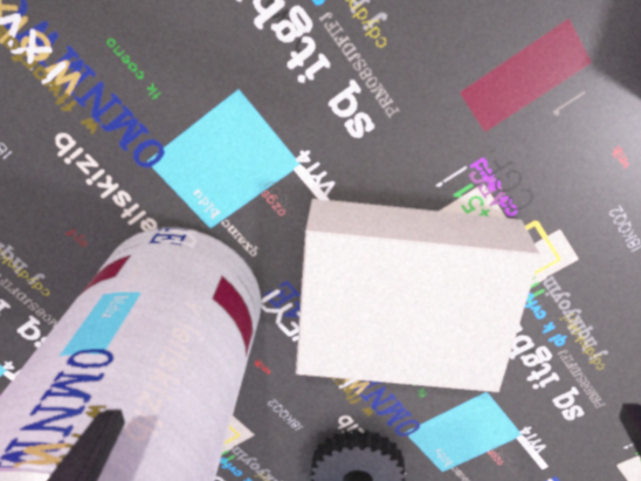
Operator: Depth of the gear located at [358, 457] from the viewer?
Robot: 273 mm
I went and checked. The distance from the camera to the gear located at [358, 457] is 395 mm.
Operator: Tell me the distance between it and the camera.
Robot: 395 mm
